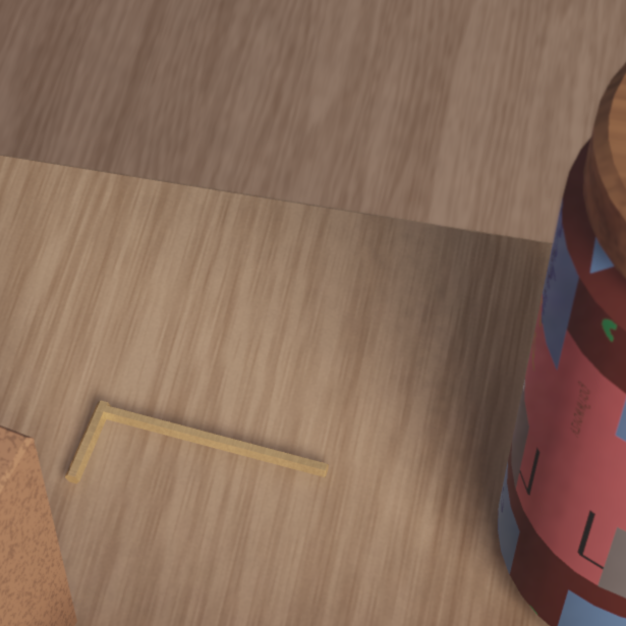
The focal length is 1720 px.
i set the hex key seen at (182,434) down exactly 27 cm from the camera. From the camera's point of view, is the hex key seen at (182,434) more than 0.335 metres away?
No
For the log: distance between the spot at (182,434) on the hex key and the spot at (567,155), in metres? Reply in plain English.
Straight-line distance, the spot at (182,434) on the hex key to the spot at (567,155): 0.886 metres.
